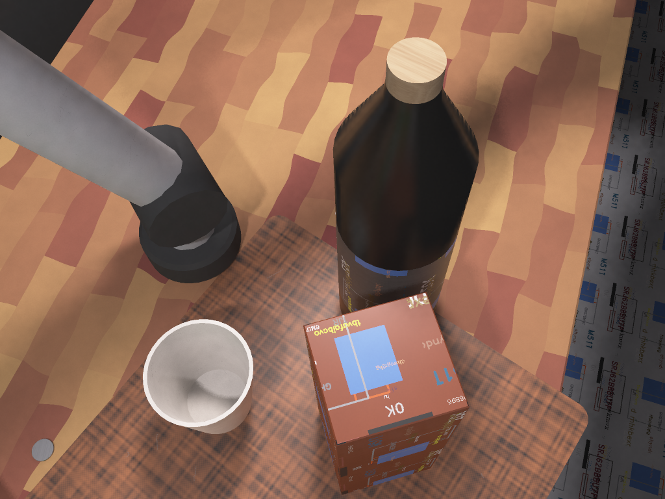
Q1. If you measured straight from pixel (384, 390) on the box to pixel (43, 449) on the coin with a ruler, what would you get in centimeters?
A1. 34.2 cm

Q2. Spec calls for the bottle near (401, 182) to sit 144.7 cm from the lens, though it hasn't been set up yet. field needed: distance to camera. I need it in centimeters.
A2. 37.8 cm

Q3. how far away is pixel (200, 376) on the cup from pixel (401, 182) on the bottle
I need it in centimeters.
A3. 29.6 cm

